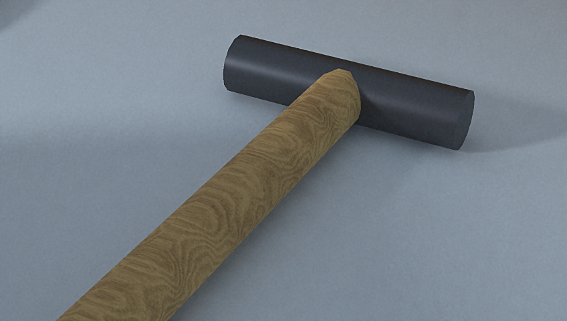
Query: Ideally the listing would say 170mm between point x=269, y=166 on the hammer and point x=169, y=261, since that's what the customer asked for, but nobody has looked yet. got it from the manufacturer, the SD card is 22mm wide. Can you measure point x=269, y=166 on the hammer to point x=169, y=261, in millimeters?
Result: 72
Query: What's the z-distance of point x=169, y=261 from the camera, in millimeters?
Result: 376
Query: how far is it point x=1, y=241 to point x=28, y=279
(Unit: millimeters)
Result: 27
